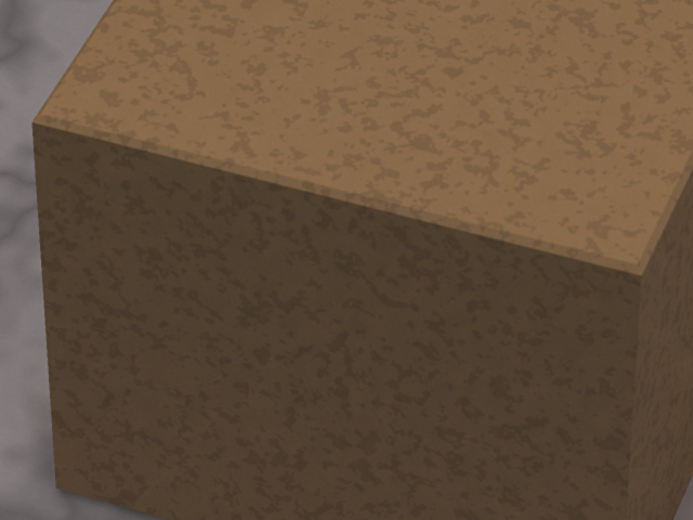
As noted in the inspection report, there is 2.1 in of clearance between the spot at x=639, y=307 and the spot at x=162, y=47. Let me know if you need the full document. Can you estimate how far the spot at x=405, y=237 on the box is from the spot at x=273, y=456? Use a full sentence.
In the real scene, the spot at x=405, y=237 on the box and the spot at x=273, y=456 are separated by 1.4 in, point to point.

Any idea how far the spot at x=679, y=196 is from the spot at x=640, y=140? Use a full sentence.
The direct distance between the spot at x=679, y=196 and the spot at x=640, y=140 works out to 0.3 in.

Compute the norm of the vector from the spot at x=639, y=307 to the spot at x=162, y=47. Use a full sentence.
Measured in 3D, the distance from the spot at x=639, y=307 to the spot at x=162, y=47 is 2.1 in.

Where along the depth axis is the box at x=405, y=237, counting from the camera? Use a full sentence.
In camera coordinates, the box at x=405, y=237 has a depth of 14.9 in.

